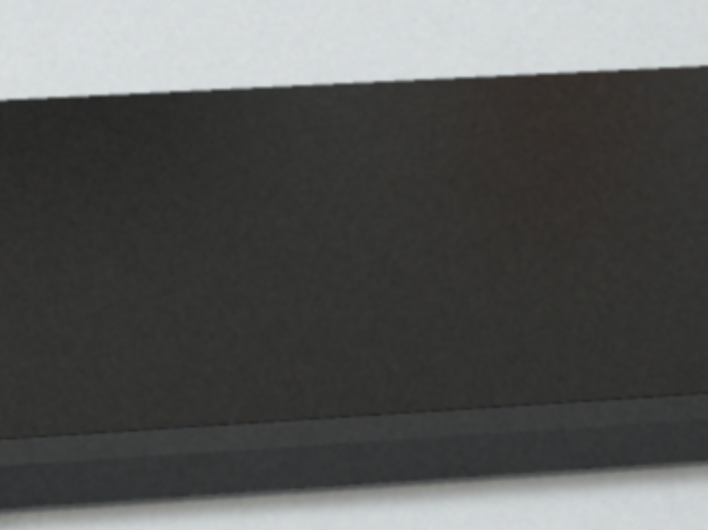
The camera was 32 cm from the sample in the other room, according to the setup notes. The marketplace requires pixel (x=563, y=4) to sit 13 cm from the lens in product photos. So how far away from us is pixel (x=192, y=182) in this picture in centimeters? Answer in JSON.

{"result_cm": 22}

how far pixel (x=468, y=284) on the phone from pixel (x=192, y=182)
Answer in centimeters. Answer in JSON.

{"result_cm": 3.7}

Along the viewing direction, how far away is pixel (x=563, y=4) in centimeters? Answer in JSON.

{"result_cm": 27.5}

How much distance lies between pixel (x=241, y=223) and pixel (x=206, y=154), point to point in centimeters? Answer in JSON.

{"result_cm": 1.6}

